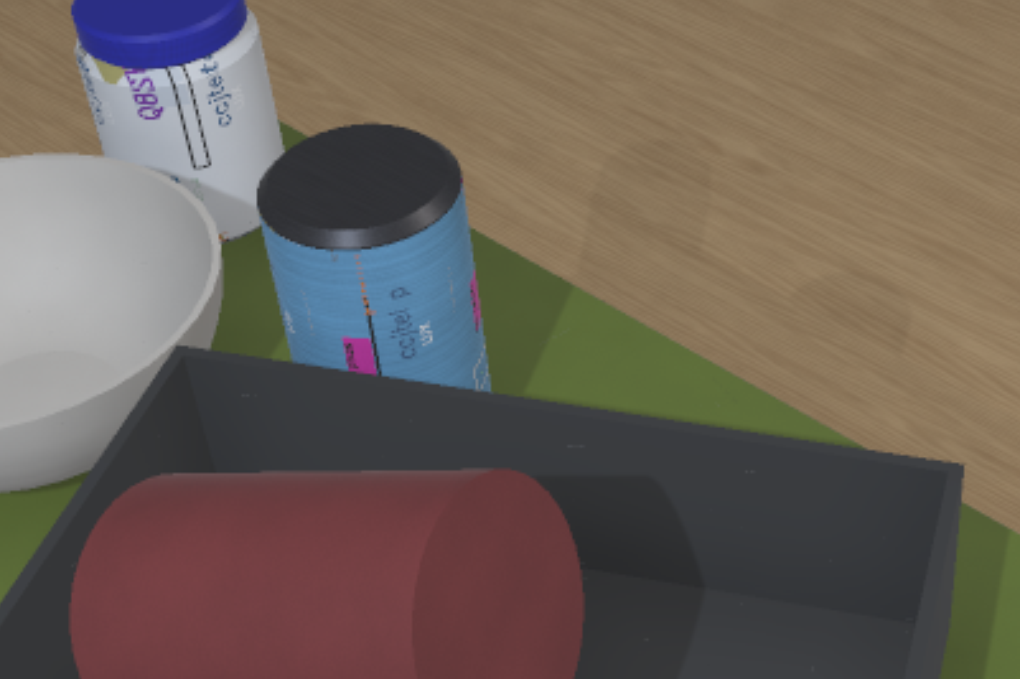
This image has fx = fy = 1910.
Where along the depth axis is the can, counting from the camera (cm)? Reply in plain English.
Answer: It's roughly 59.8 cm from the lens.
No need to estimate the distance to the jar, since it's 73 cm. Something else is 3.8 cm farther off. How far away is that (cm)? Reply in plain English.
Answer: Going by the figure you gave, it's 76.8 cm.
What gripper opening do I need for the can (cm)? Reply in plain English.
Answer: 6.4 cm wide.
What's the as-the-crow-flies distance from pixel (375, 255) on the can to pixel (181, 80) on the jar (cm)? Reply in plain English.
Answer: 18.1 cm
